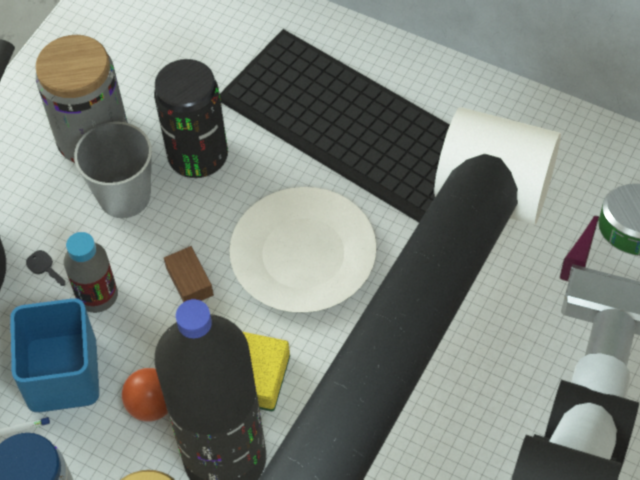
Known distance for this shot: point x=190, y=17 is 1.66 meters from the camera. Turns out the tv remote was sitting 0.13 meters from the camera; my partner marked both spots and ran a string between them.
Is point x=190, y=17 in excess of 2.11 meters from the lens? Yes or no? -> No.
